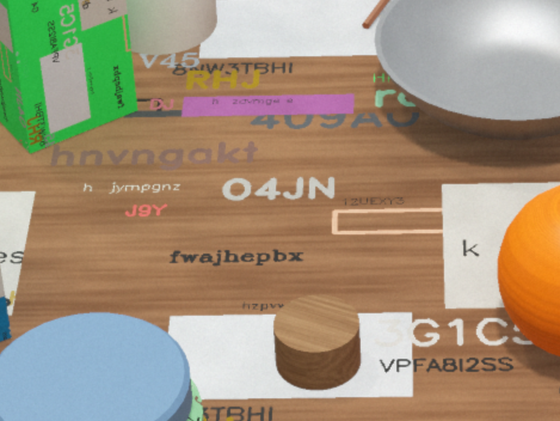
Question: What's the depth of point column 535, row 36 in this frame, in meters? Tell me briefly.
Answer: Close to 1.254 metres.

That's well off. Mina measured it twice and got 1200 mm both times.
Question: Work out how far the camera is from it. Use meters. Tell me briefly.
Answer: 1.2 metres, as you mentioned.

